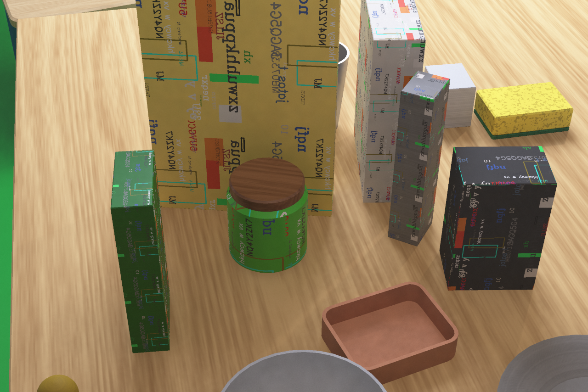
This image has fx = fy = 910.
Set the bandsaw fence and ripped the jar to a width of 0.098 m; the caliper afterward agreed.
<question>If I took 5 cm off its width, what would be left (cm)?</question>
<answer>4.8 cm.</answer>
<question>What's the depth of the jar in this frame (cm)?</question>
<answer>109.7 cm.</answer>
